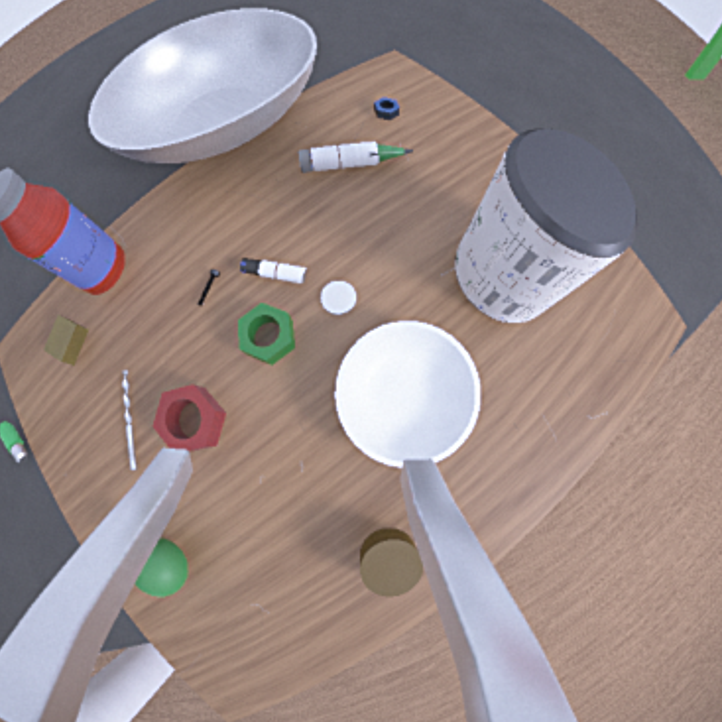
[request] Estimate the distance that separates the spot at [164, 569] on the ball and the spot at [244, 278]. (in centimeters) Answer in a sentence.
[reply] The direct distance between the spot at [164, 569] on the ball and the spot at [244, 278] works out to 19.5 cm.
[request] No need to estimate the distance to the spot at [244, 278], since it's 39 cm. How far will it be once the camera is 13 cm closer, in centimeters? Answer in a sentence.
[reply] It works out to 26 cm.
